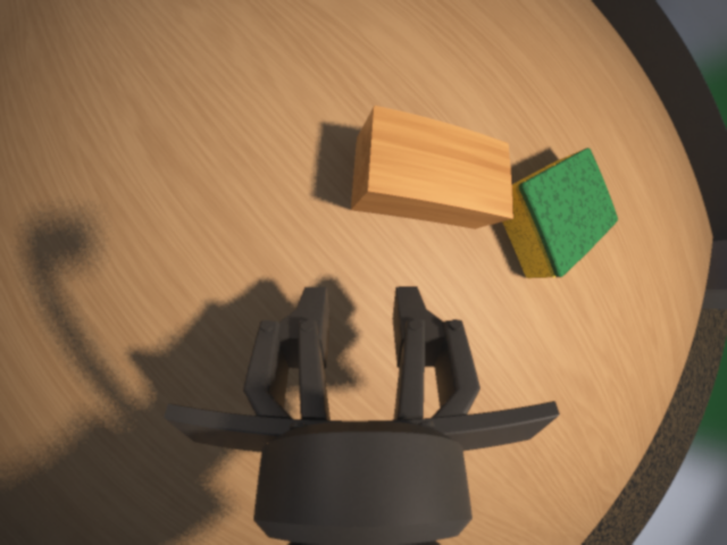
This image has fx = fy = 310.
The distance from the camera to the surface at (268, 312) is 15.7 centimeters.
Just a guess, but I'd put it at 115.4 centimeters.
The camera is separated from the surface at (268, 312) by 15.7 centimeters.
